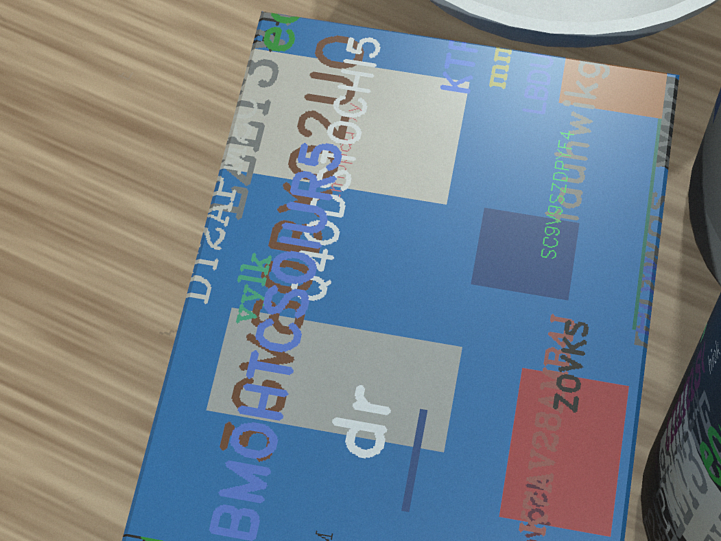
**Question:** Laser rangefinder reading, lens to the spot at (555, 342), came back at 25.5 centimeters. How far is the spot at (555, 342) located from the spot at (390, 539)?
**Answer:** It comes to 4.2 centimeters.

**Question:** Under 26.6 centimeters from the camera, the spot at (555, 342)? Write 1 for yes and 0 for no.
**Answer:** 1

